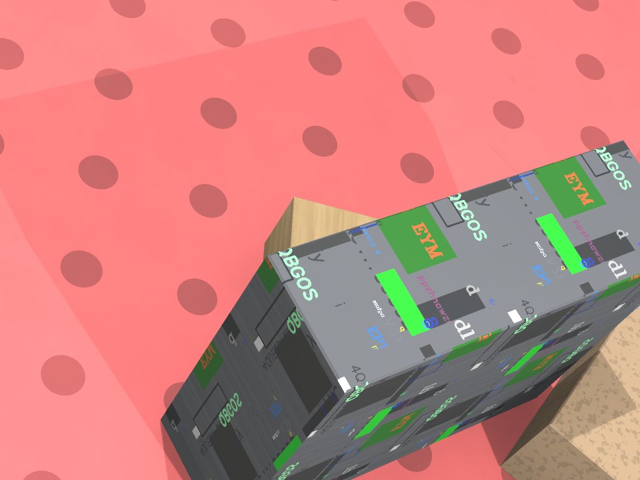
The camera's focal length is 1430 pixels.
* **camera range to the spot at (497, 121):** 0.8 m
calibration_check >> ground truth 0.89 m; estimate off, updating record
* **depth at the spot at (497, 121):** 0.89 m
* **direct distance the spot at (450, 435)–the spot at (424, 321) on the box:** 0.19 m
